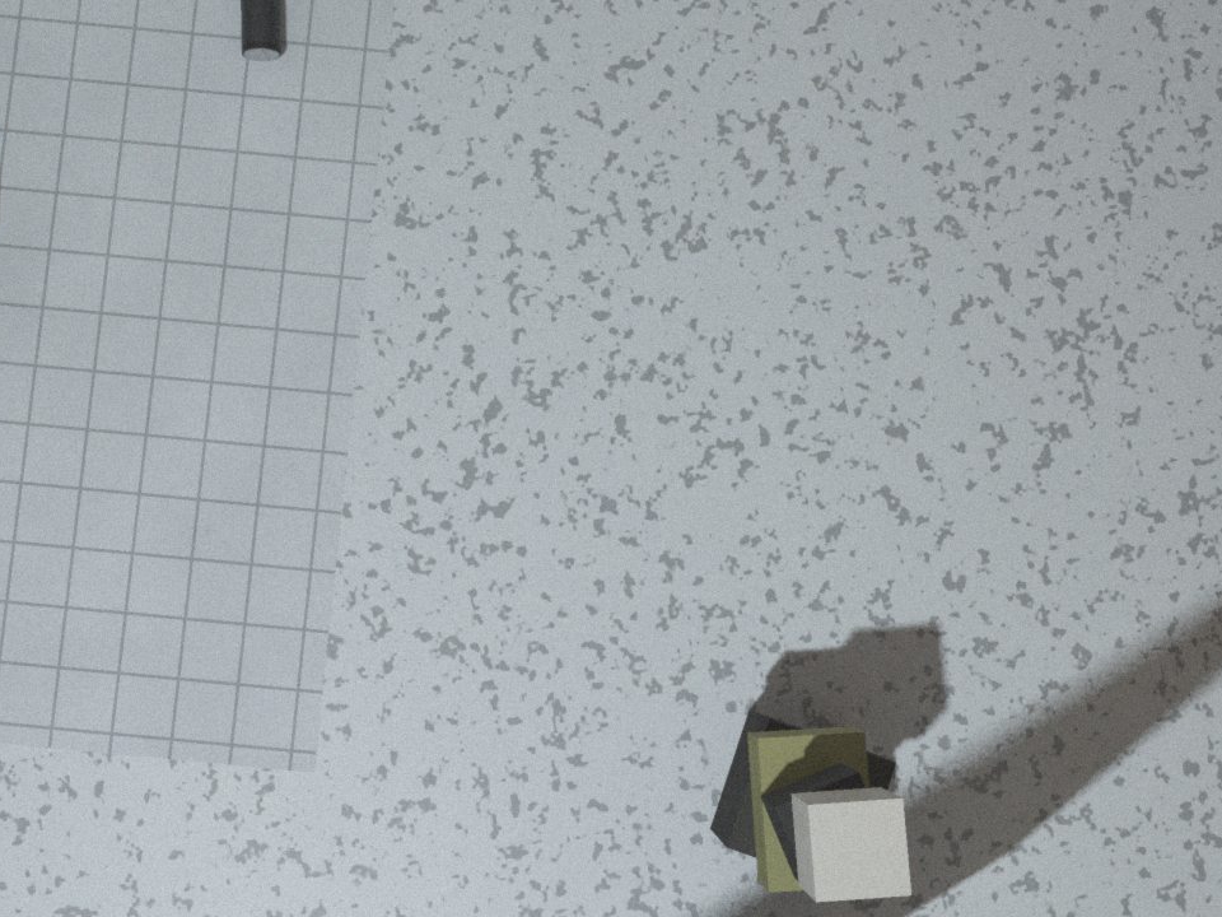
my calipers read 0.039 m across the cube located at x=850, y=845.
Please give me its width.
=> 0.039 m
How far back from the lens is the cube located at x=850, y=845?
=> 0.568 m
